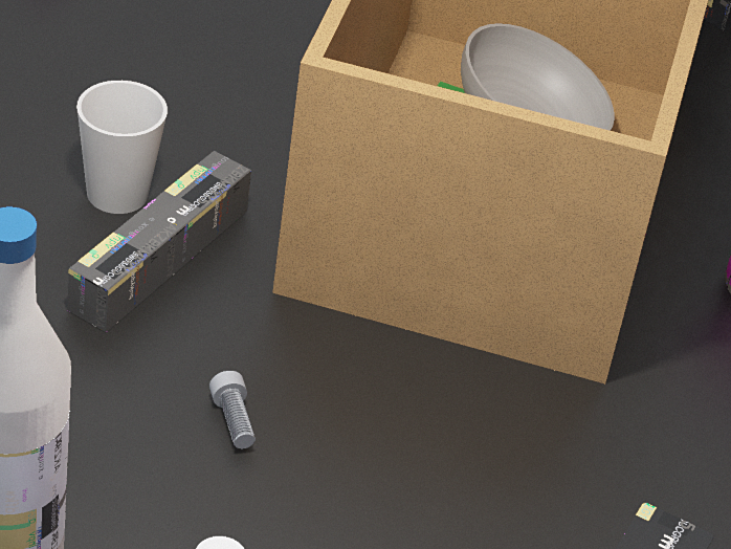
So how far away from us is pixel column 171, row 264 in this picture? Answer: roughly 1.67 metres
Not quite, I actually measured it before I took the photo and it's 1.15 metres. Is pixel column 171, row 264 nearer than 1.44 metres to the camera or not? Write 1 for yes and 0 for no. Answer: 1
